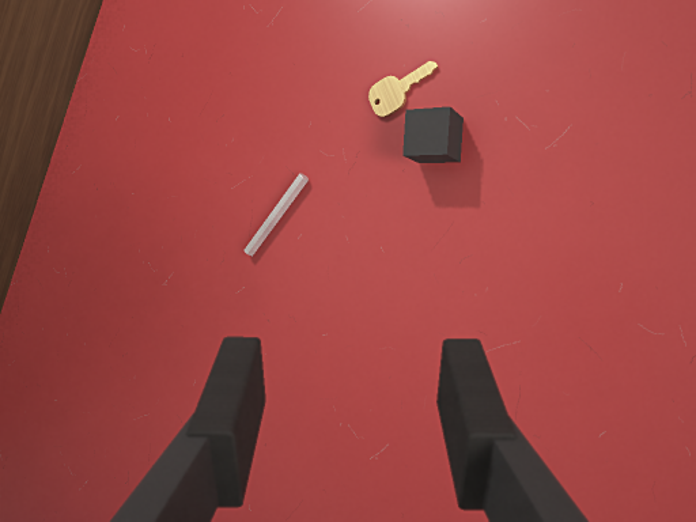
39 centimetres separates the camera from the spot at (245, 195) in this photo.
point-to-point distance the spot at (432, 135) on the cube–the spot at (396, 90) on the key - 5.4 centimetres
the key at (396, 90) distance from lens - 32.8 centimetres
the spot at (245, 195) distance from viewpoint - 39 centimetres
